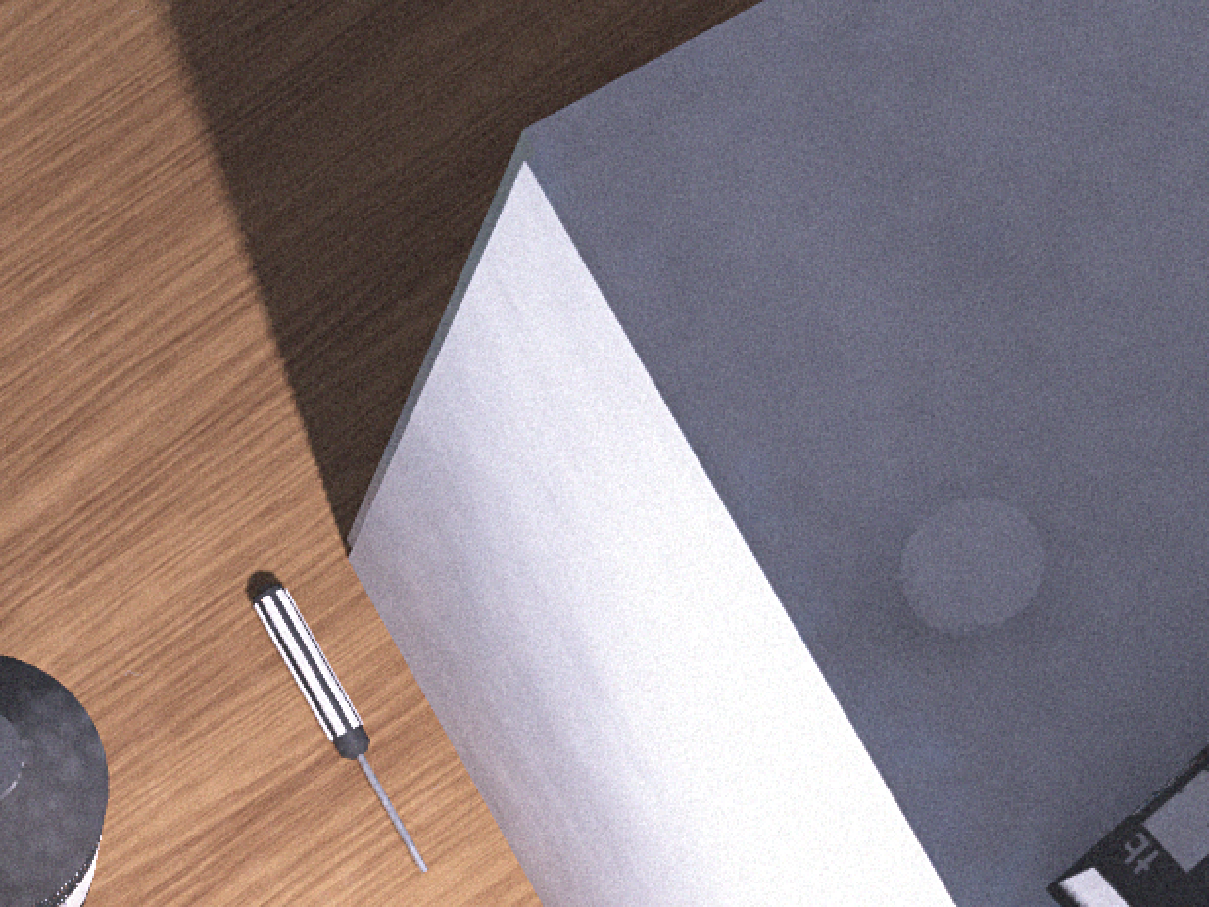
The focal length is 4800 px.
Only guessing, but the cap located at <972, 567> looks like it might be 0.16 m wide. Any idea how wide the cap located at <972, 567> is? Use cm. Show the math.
Depth ≈ 118.7 cm
Edge pixels: (916, 611), (1028, 521)
Apparent span = √((1028 - 916)² + (611 - 521)²) = 144 px
Physical span = depth × apparent span / focal length = 118.7 × 144 / 4800 = 3.6 cm
